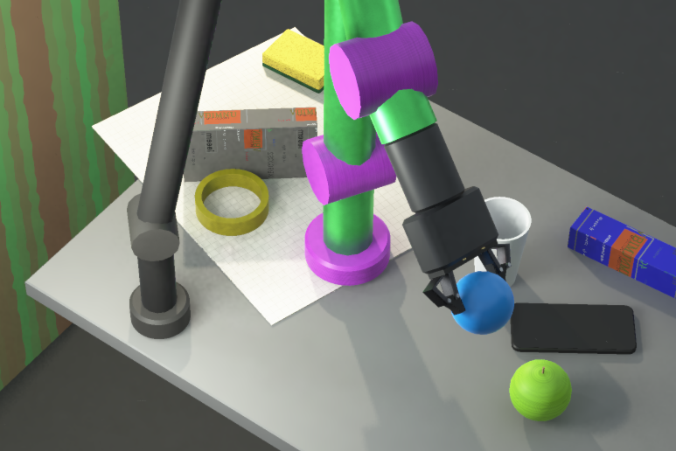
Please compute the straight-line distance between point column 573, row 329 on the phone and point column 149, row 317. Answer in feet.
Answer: approx. 1.7 feet
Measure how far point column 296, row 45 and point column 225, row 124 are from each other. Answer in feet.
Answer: approx. 0.8 feet
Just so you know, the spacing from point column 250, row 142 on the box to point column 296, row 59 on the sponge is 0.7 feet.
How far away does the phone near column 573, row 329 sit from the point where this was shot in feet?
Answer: approx. 8.4 feet
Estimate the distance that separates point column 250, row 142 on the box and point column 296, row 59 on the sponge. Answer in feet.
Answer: 0.7 feet
